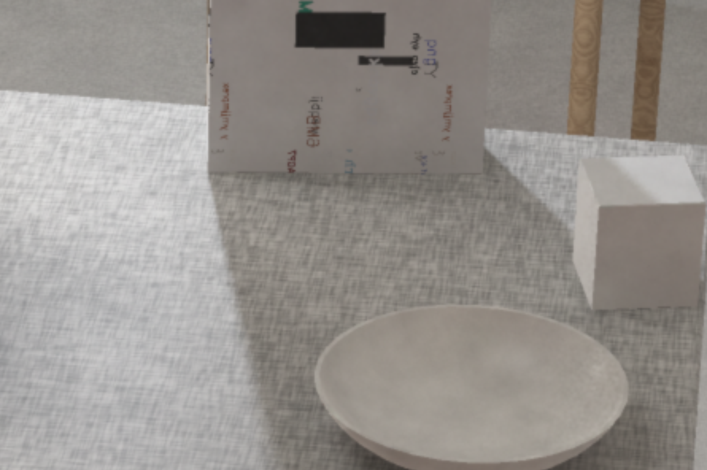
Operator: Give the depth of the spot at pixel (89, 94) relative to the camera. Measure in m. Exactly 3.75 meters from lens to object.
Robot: 3.75 meters.
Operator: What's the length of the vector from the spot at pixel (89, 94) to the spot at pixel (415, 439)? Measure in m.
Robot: 1.88 meters.
